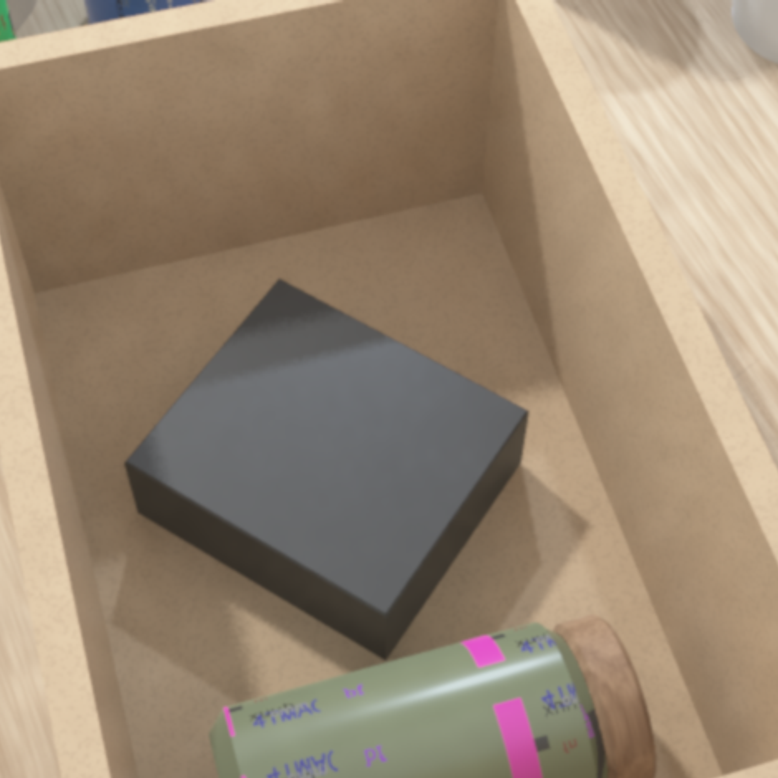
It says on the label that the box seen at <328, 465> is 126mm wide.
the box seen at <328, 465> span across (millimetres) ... 126
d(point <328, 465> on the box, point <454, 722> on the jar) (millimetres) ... 126
